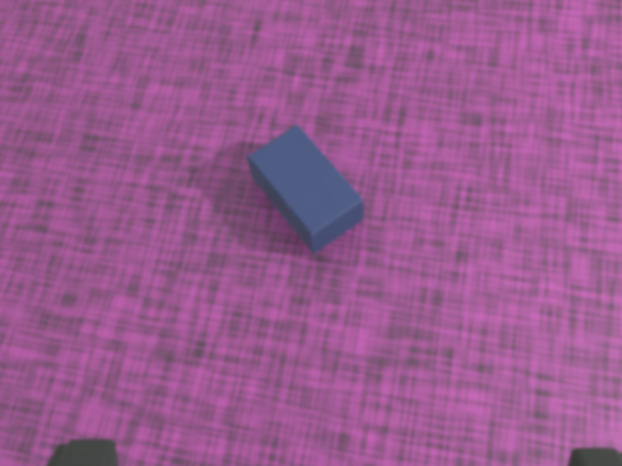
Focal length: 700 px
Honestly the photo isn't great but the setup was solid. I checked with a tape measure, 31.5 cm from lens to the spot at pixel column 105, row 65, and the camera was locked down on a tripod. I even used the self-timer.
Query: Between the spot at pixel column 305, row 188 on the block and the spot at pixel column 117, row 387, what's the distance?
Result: 10 cm
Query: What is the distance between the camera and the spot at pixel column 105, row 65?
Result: 31.5 cm
